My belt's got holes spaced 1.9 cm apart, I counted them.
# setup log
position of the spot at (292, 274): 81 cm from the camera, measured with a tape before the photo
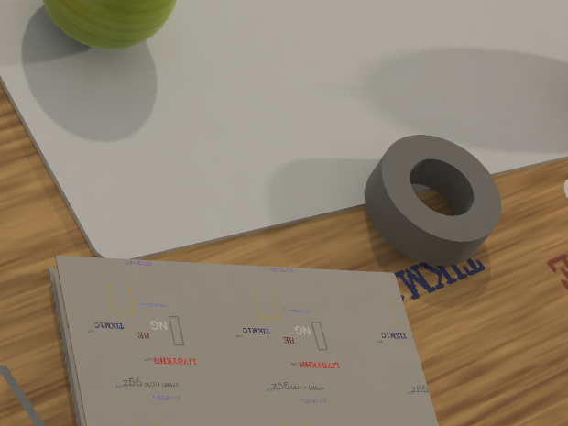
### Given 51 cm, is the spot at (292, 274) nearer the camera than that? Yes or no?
no

